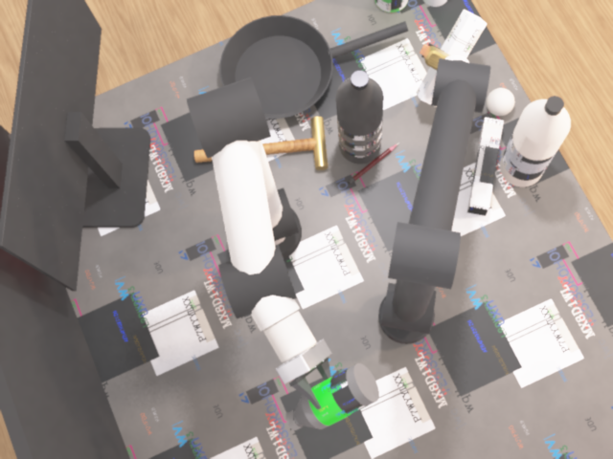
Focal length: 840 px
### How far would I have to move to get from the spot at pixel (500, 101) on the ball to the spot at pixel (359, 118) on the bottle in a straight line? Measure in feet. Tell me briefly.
approx 1.2 feet

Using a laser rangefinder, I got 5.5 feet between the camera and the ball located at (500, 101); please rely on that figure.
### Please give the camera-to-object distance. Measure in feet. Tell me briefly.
That's 5.5 feet.

